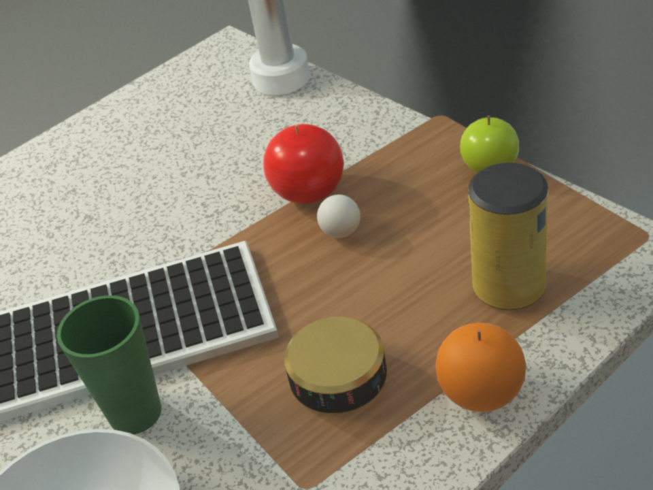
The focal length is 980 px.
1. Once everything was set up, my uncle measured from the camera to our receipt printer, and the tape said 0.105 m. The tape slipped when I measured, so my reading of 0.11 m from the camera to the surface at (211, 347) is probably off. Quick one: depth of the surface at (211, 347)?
0.881 m
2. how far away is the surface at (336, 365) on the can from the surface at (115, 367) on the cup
0.18 m
